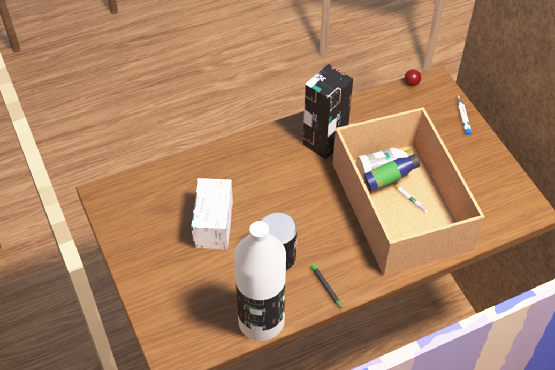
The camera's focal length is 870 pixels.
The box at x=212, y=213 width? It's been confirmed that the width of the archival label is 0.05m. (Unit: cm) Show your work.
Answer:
Depth ≈ 171.8 cm
Edge pixels: (193, 211), (230, 215)
Span in pixels = sqrt((230 - 193)^2 + (215 - 211)^2) = 37 px
Actual span = depth * span in pixels / focal length = 171.8 * 37 / 870 = 7.3 cm
